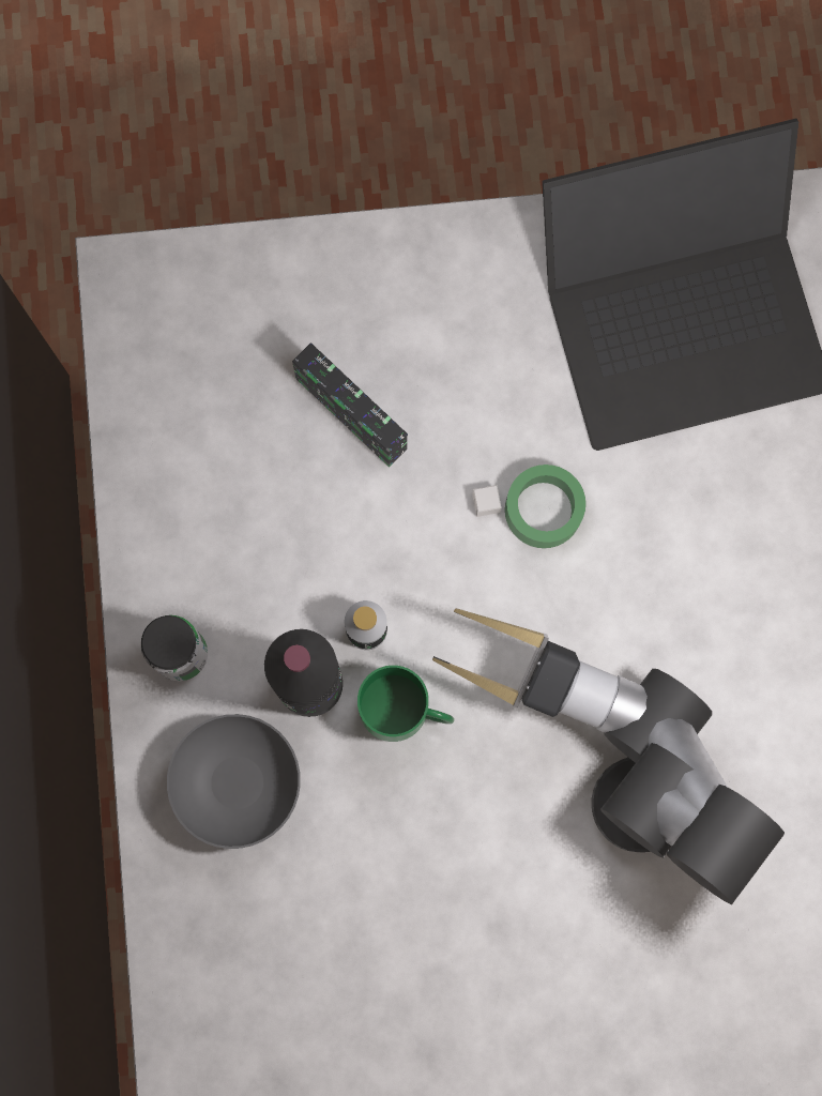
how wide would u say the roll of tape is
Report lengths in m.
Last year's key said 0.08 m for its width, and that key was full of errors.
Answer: 0.1 m
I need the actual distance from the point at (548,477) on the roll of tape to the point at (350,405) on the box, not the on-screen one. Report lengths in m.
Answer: 0.28 m
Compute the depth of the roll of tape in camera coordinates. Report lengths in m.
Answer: 2.37 m
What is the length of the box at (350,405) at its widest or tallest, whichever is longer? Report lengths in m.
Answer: 0.19 m
